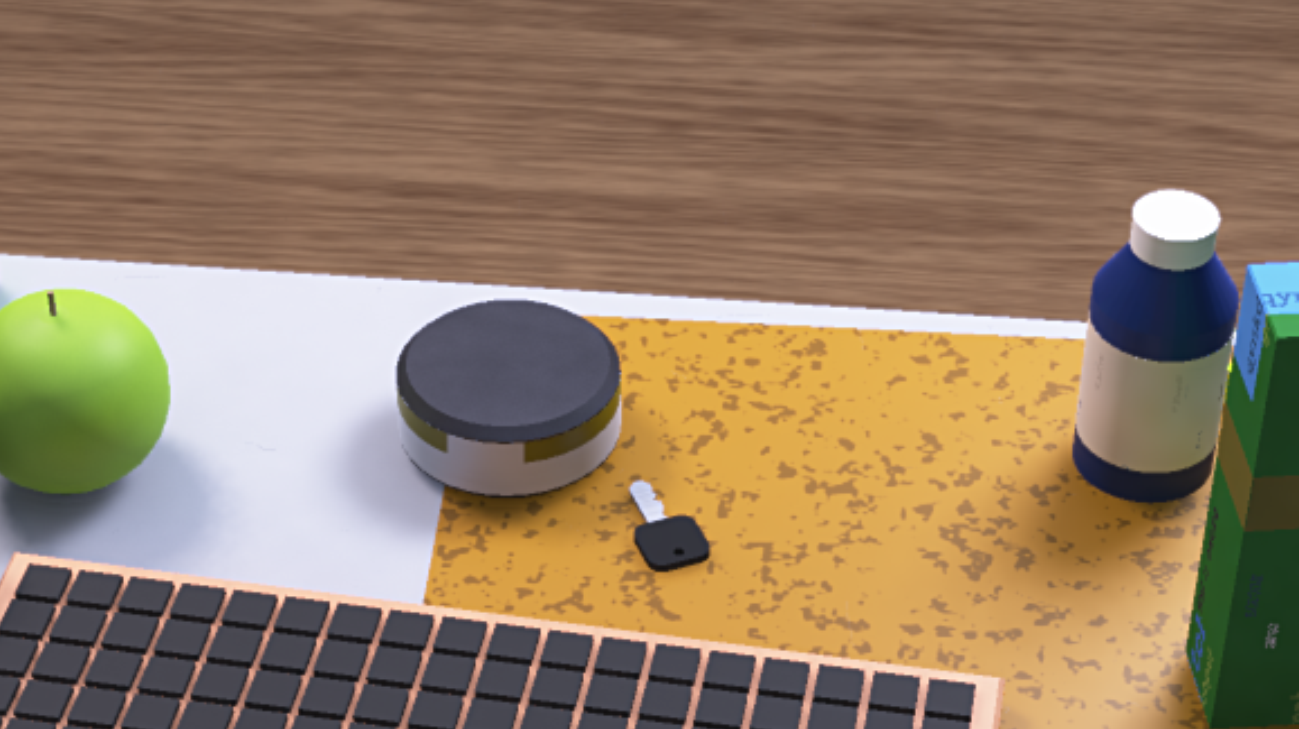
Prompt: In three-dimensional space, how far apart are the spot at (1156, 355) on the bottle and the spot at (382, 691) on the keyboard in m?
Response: 0.303

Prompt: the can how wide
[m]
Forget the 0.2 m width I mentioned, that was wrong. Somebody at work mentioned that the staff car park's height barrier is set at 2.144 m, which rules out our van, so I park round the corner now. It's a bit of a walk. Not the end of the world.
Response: 0.083

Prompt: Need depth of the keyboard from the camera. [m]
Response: 1.075

